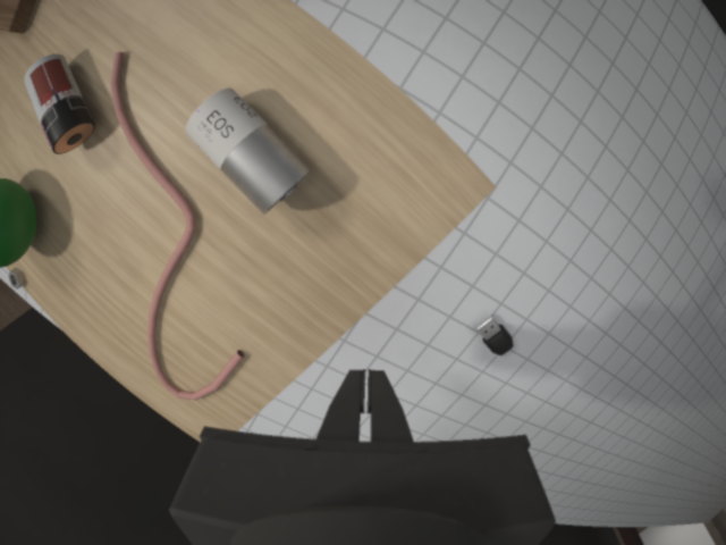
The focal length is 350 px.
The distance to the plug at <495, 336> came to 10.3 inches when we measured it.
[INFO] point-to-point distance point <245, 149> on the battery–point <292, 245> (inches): 3.3
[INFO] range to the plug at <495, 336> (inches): 10.3
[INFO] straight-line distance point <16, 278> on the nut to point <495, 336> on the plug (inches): 18.9
